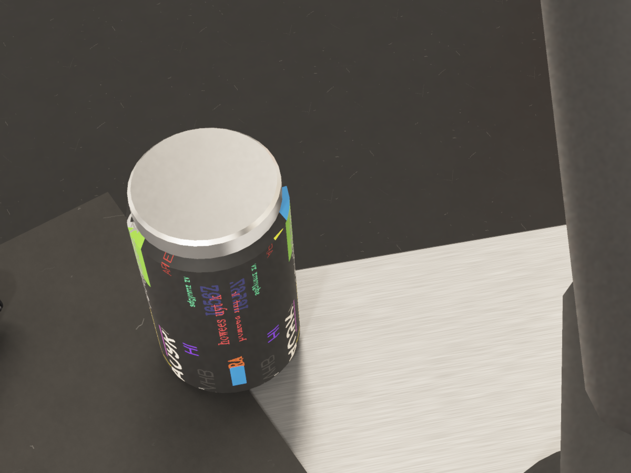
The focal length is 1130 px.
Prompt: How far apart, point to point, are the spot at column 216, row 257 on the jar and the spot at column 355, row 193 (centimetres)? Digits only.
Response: 142

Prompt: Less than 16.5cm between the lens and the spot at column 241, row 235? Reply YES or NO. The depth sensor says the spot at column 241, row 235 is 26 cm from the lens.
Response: NO

